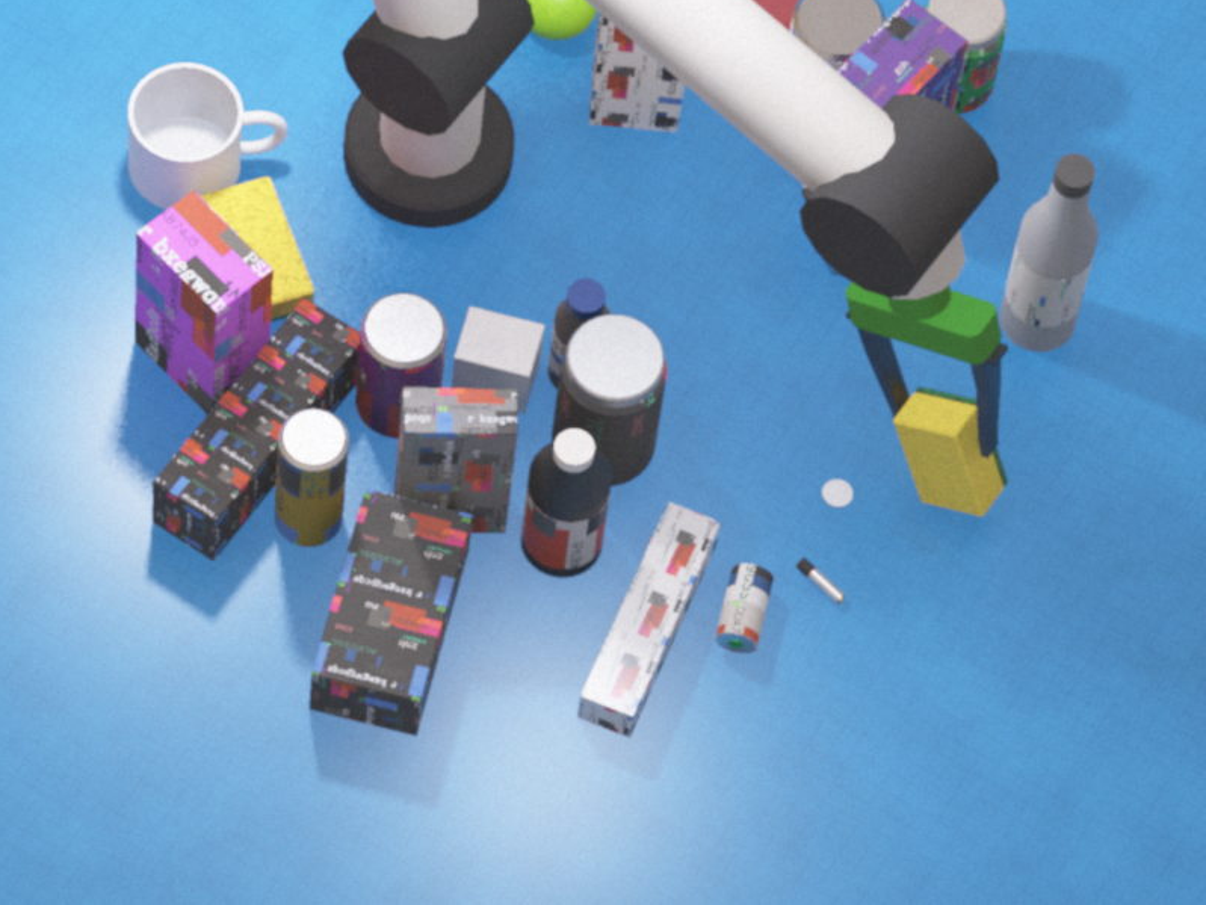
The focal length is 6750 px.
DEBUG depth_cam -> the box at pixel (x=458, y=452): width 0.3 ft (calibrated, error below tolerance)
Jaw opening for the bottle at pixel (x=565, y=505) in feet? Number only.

0.2

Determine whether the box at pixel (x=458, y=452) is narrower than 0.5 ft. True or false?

true

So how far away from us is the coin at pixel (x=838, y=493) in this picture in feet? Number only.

17.9

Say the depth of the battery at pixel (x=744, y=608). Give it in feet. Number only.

17.6

